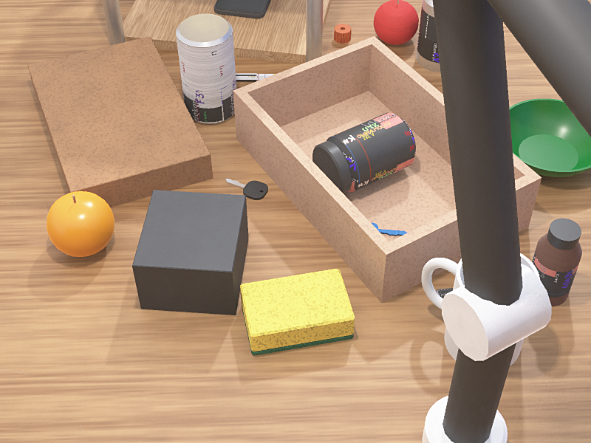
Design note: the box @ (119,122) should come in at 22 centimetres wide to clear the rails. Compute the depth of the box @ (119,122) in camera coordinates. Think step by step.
Physical size ≈ 16.1 cm
Edge pixels: (52, 140), (184, 103)
Size in pixels = √((184 − 52)² + (140 − 103)²) = 137 px
Focal length ≈ 910 px
Distance = focal length × physical size ÷ size in pixels = 910 × 16.1 ÷ 137 = 106.9 cm
